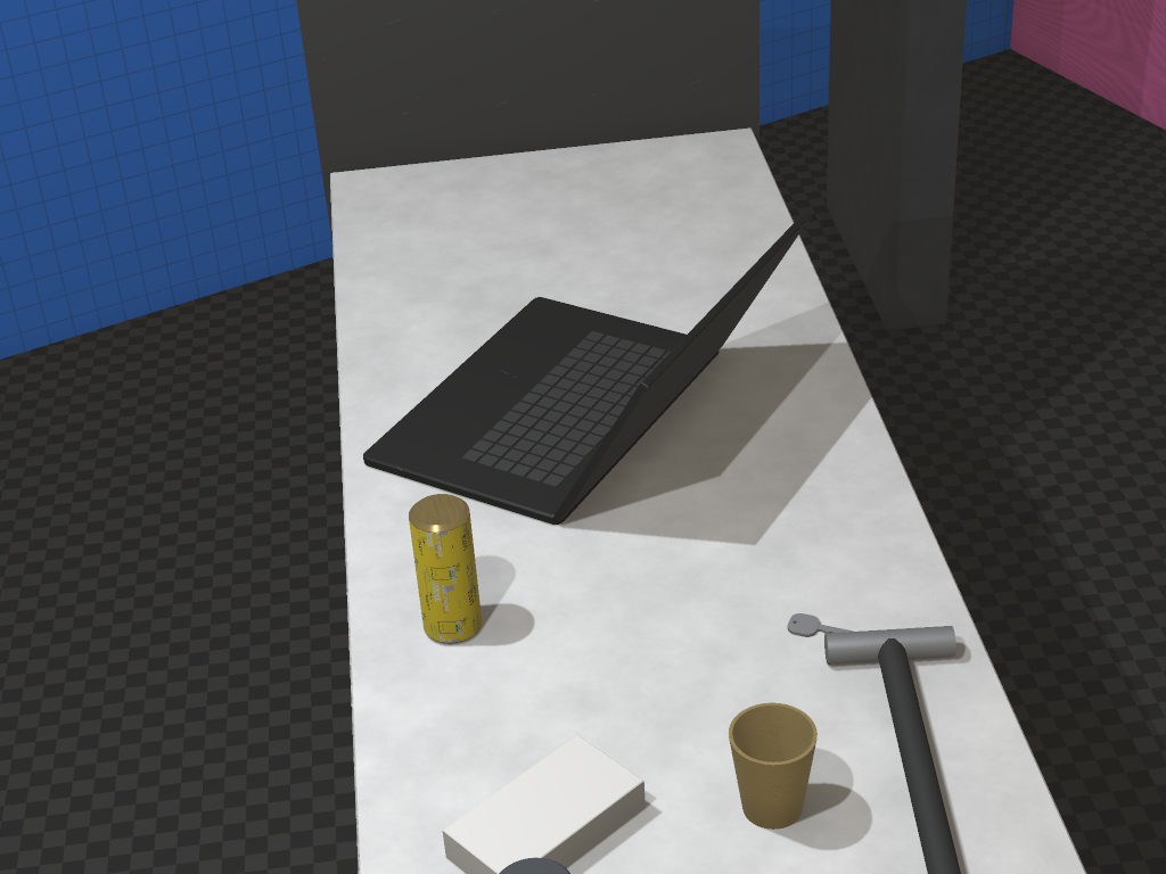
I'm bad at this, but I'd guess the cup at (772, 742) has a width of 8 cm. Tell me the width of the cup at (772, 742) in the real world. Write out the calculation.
Depth ≈ 148.8 cm
Edges: (735, 766), (811, 766)
Size in pixels = 811 - 735 = 76 px
Focal length ≈ 1930 px
Real size = depth × size in pixels / focal length = 148.8 × 76 / 1930 = 5.9 cm
